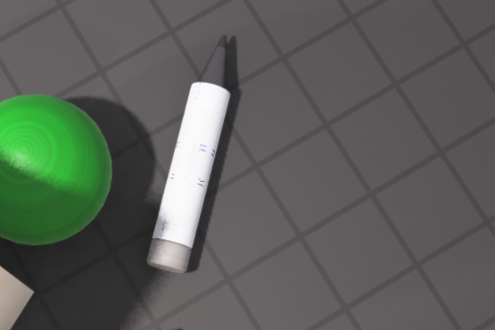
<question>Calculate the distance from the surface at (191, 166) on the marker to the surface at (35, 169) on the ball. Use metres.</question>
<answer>Somewhere around 0.08 m.</answer>
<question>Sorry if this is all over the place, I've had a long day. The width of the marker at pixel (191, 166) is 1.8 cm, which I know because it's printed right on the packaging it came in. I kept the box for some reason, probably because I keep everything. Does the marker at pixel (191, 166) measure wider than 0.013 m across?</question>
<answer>yes</answer>
